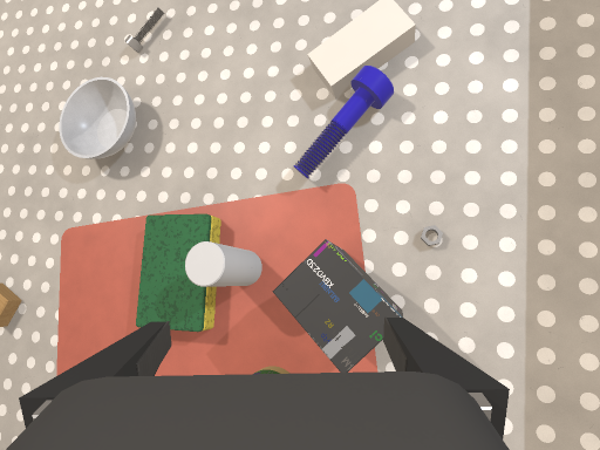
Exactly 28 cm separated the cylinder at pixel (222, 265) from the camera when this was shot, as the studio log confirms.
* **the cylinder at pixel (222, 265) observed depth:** 28 cm
